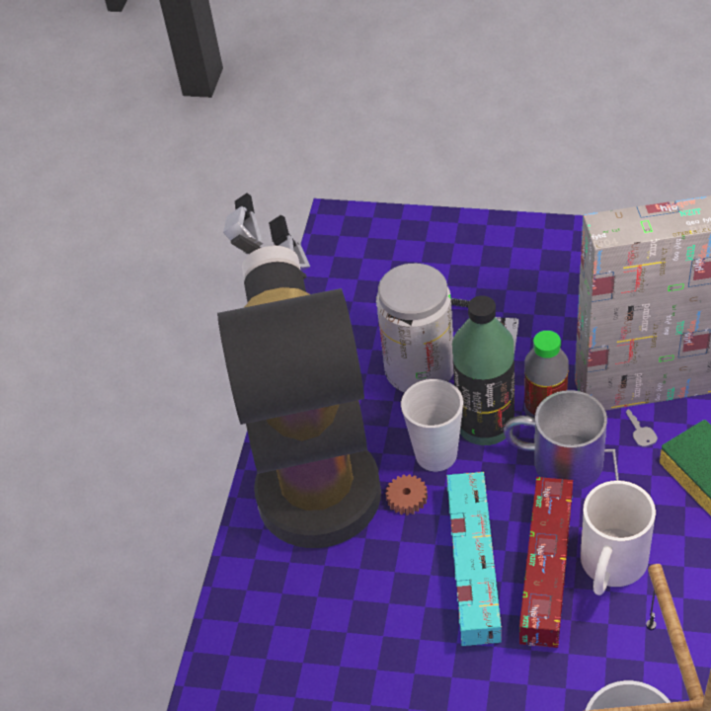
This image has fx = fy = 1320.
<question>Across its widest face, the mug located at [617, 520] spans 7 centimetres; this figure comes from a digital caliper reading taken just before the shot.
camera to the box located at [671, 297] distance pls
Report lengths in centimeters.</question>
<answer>approximately 141 centimetres</answer>
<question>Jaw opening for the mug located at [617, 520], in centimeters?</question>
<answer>7 centimetres</answer>
